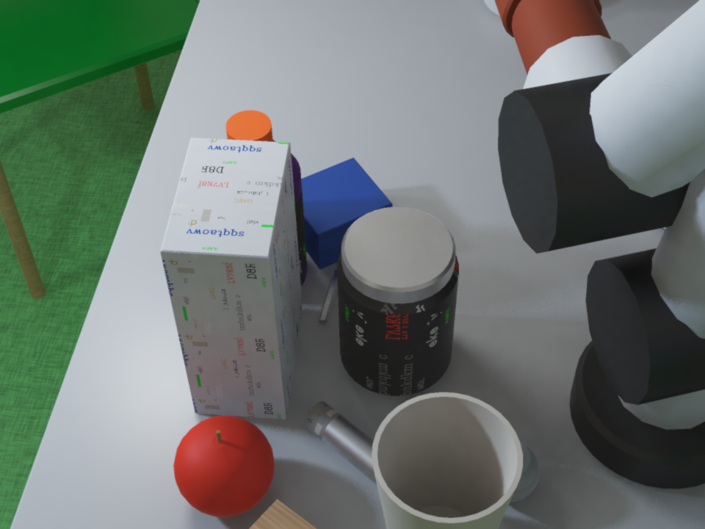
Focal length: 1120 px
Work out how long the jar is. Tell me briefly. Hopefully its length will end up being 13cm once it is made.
It's 12.9cm long.
